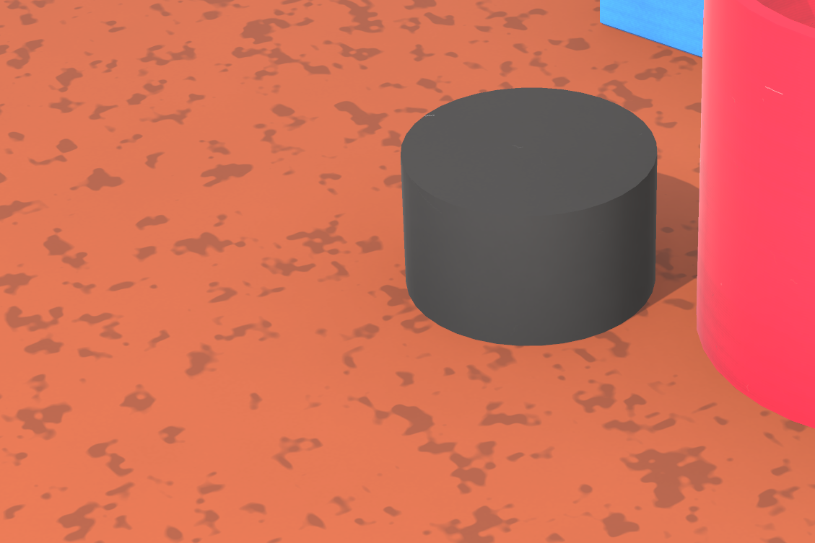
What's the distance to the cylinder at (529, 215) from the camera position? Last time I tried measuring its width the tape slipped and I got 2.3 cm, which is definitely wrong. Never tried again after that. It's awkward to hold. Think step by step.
True span ≈ 4.9 cm
Opposite edges: (403, 216), (655, 216)
Span in the image = 655 - 403 = 252 px
Focal length ≈ 2740 px
Depth = focal length · true span / span in the image = 2740 · 4.9 / 252 = 53.3 cm
